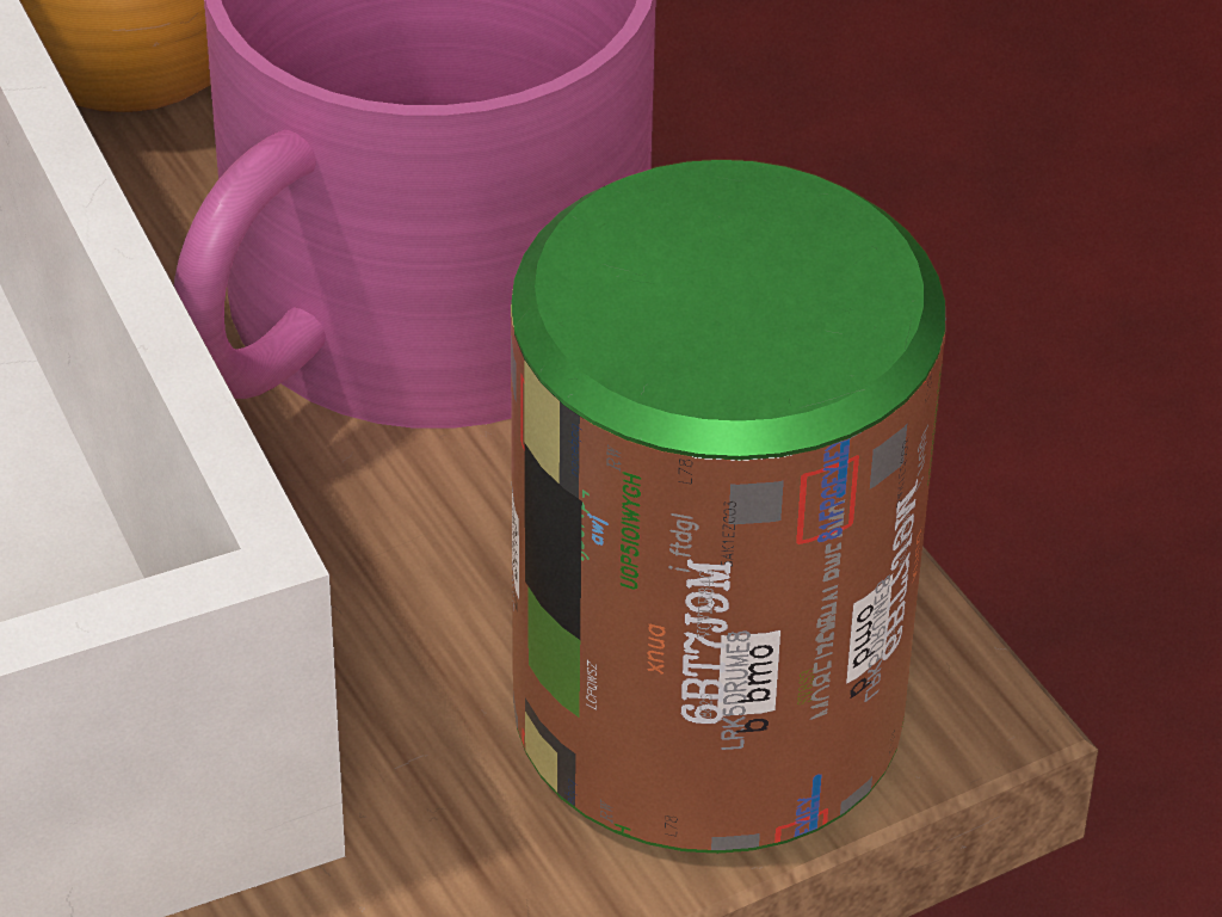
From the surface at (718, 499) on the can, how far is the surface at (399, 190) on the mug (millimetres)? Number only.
132
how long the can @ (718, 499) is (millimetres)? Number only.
126
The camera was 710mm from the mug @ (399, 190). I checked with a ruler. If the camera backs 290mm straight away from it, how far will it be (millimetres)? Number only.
1000
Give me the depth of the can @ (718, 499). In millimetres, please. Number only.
607
